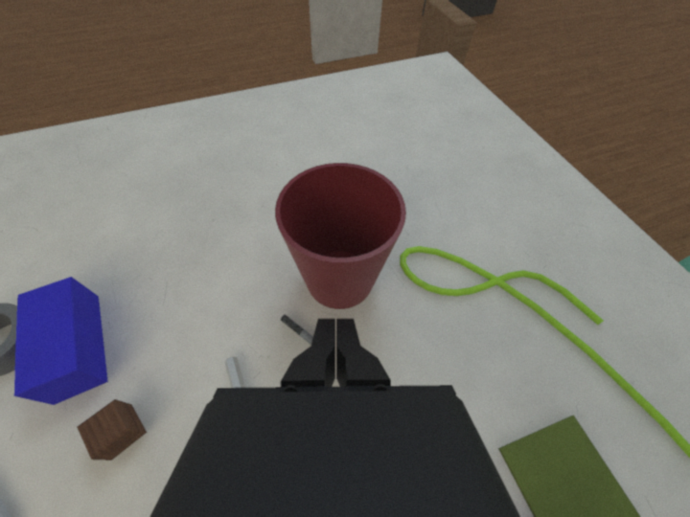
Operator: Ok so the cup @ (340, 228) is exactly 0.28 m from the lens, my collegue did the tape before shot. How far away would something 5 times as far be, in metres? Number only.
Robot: 1.4
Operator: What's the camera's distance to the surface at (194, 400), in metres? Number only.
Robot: 0.236
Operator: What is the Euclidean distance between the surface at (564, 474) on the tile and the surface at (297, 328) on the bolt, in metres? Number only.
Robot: 0.204
